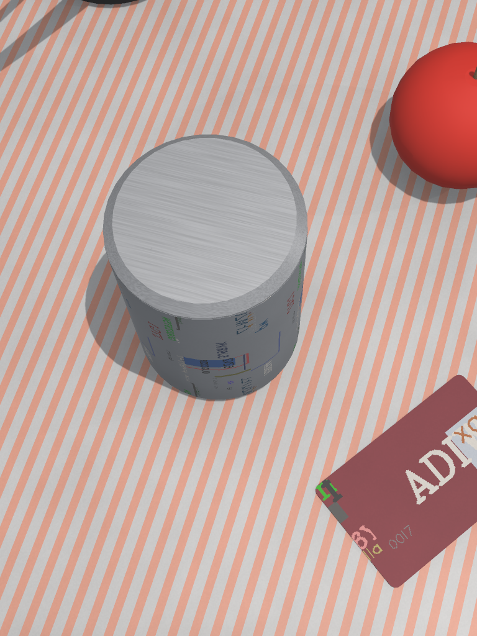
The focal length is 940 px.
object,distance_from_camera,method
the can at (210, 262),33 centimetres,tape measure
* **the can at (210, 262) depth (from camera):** 33 centimetres
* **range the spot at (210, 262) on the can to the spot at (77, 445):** 13 centimetres
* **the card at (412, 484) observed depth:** 41 centimetres
